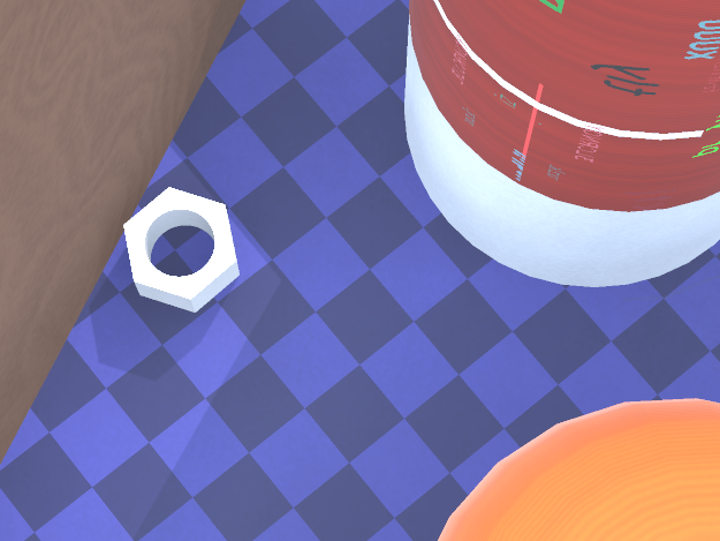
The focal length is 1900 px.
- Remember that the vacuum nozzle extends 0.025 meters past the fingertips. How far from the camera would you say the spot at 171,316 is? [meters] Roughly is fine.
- 0.3 meters
